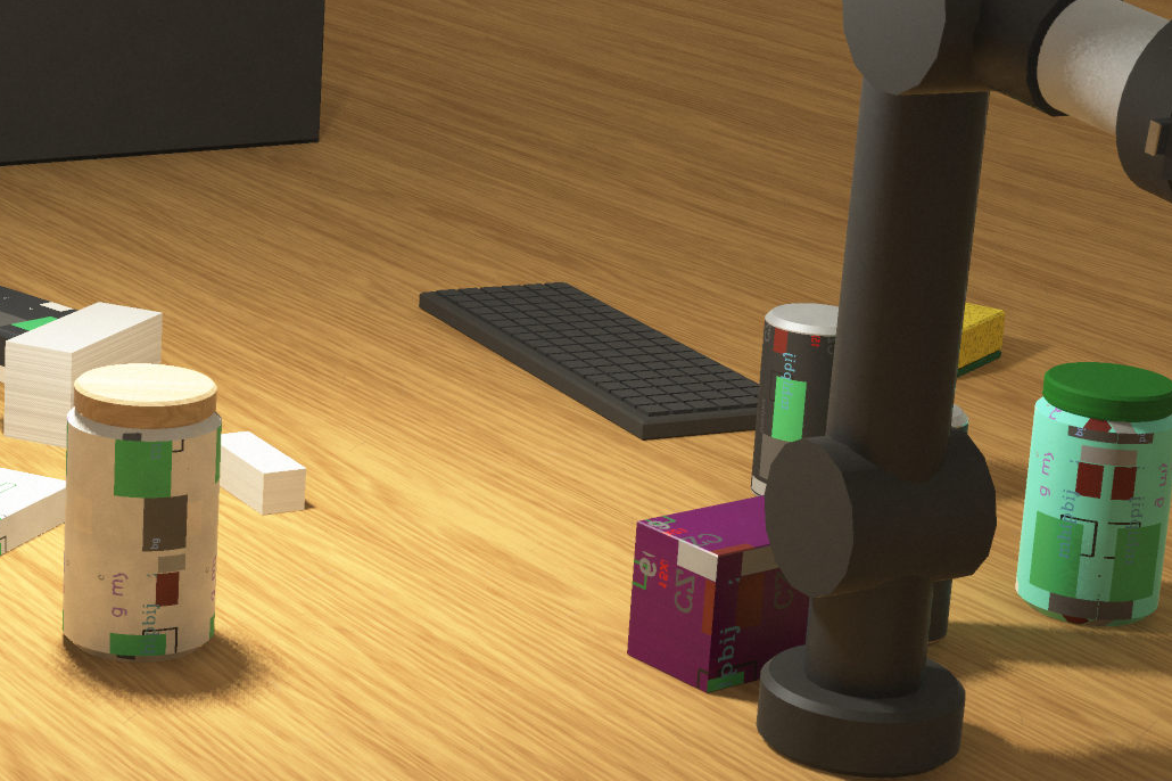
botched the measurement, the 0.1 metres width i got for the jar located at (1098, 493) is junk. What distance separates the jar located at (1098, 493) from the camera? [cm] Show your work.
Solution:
Actual size ~ 8.1 cm
Endpoints: (1027, 486), (1169, 502)
Size in the image = sqrt((1169 - 1027)**2 + (502 - 486)**2) = 143 px
Focal length ~ 3000 px
Depth = focal length * actual size / size in the image = 3000 * 8.1 / 143 = 169.9 cm
